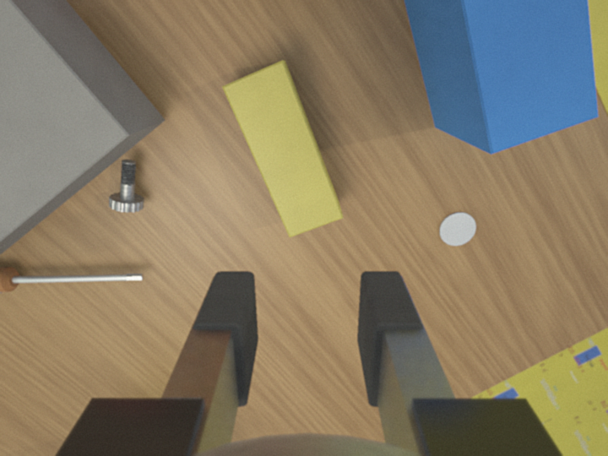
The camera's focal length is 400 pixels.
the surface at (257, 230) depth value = 256 millimeters
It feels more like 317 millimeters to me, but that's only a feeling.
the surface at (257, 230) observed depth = 256 millimeters
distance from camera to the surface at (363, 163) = 240 millimeters
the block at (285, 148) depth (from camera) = 208 millimeters
